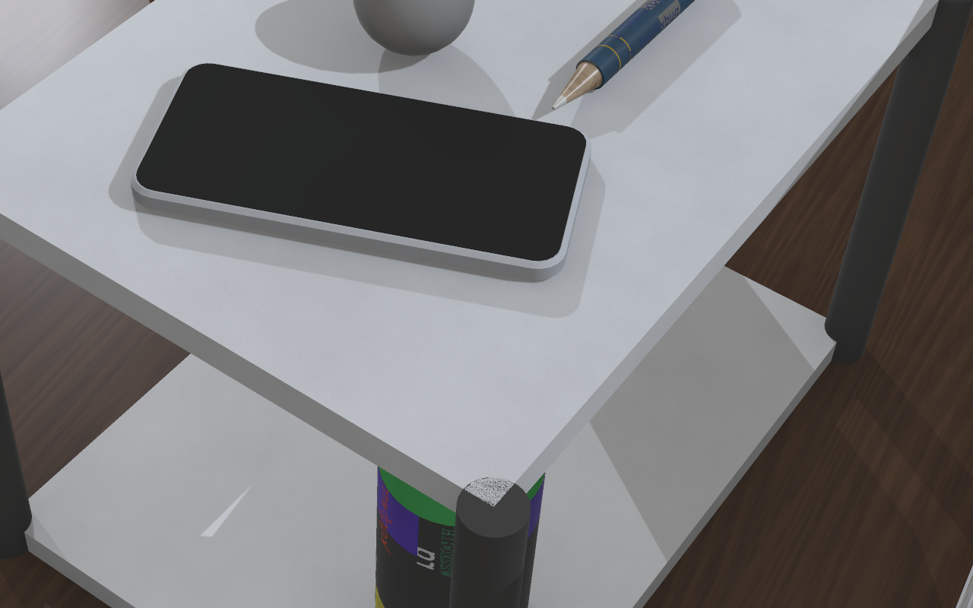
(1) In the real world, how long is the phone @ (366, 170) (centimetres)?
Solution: 14.2 centimeters
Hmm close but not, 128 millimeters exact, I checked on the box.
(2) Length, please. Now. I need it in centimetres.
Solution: 12.8 centimeters
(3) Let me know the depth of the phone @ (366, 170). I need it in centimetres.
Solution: 52.5 centimeters
